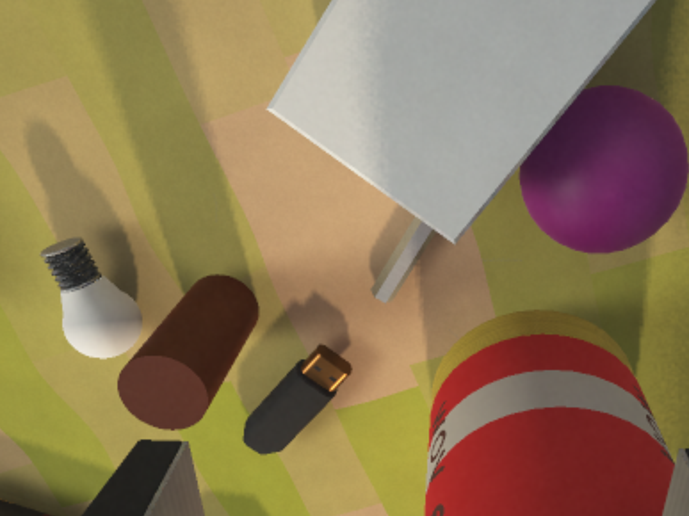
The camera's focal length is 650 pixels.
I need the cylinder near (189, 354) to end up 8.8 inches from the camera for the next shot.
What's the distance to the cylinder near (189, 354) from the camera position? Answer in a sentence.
I'd estimate 6.5 inches.
